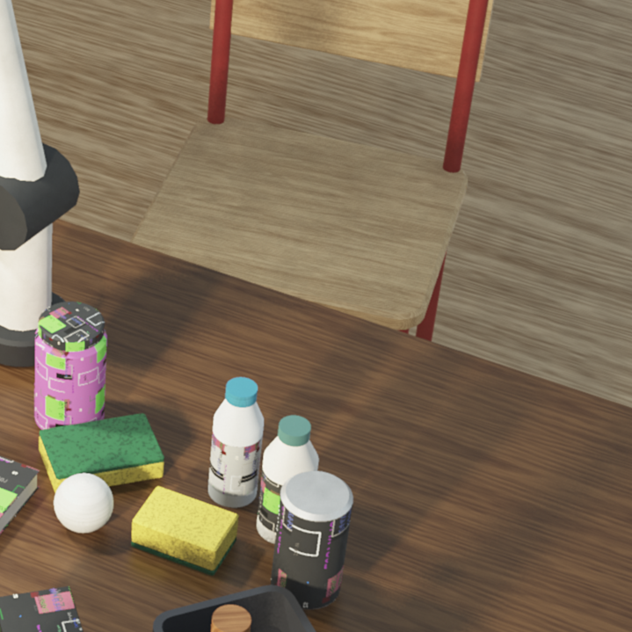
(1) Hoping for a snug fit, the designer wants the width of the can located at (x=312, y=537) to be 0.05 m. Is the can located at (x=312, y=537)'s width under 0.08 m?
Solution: Yes
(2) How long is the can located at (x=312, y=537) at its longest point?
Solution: around 0.13 m
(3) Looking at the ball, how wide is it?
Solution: My estimate is 0.06 m.
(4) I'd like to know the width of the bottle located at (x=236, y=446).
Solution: That'd be about 0.05 m.
